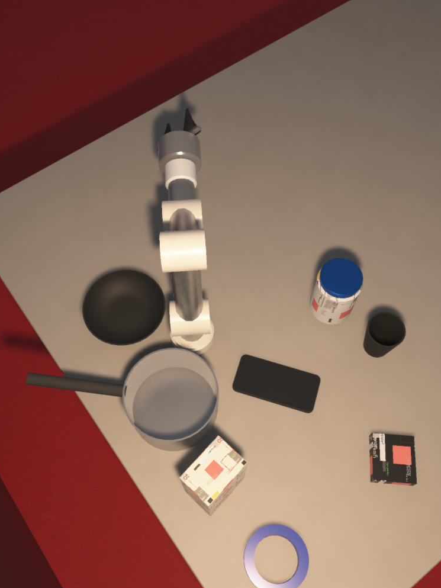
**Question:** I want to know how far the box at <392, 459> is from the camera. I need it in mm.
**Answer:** 1065 mm.

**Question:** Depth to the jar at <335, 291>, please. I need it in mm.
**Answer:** 1091 mm.

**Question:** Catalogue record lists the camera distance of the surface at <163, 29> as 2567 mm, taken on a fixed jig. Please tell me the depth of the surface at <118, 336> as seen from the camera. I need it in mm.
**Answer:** 1157 mm.

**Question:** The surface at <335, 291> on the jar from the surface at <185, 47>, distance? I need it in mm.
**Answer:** 1825 mm.

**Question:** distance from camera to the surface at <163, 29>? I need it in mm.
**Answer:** 2567 mm.

